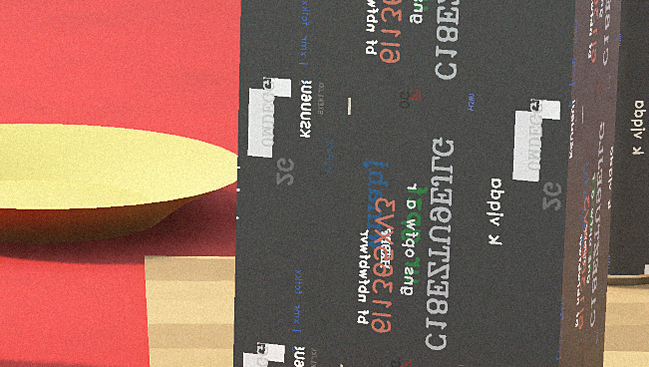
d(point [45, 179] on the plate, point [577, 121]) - 0.436 meters
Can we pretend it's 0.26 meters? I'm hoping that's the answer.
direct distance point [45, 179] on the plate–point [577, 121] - 0.436 meters
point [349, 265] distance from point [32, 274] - 0.256 meters
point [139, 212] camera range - 1.107 meters
